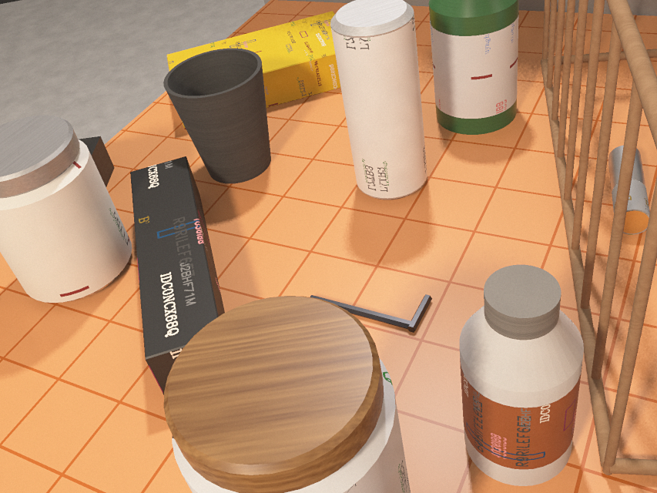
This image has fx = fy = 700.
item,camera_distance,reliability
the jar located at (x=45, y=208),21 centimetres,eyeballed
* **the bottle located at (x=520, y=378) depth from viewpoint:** 28 centimetres
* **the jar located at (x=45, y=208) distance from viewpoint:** 43 centimetres
